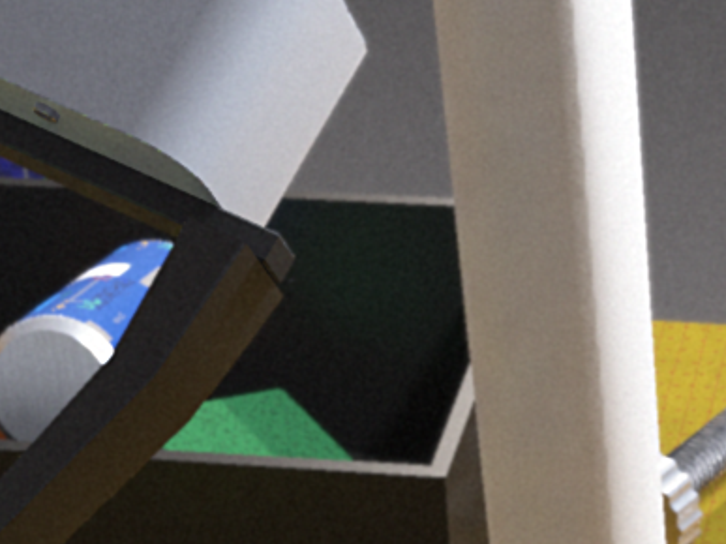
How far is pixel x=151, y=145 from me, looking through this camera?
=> 52.7 cm
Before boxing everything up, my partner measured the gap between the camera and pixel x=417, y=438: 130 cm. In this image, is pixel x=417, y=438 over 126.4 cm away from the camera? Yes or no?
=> yes
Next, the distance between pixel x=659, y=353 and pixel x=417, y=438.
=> 13.9 cm
